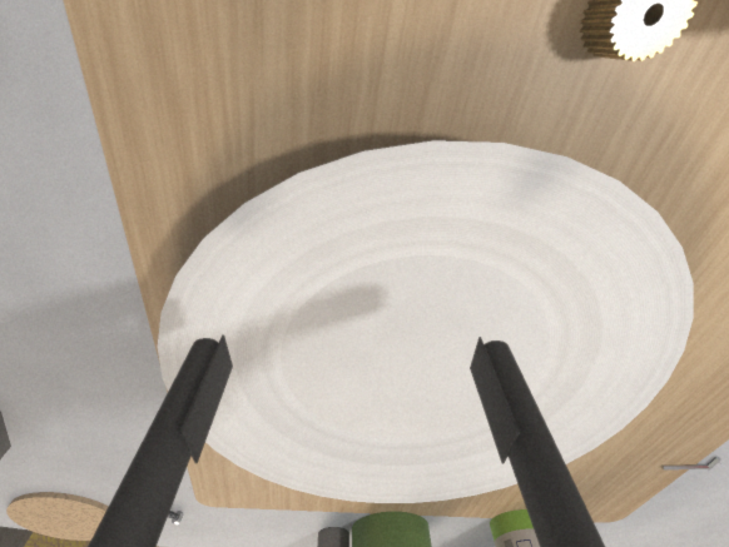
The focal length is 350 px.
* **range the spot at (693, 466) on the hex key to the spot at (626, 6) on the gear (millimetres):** 350
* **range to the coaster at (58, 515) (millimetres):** 304
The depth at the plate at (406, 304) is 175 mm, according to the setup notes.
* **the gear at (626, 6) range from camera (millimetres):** 96
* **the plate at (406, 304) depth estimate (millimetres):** 175
